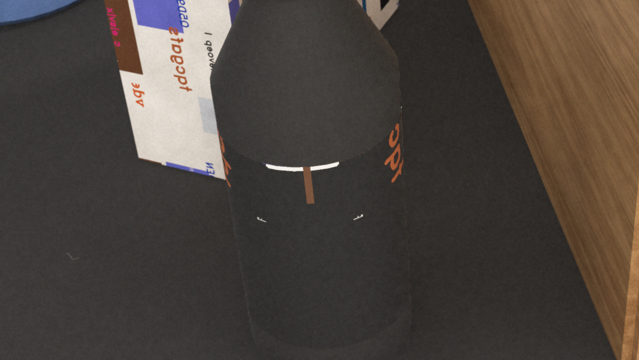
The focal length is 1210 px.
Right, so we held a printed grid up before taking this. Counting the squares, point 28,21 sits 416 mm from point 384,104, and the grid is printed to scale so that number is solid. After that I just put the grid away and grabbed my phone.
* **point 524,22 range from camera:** 624 mm.
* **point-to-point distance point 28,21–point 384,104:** 416 mm.
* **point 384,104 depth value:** 464 mm.
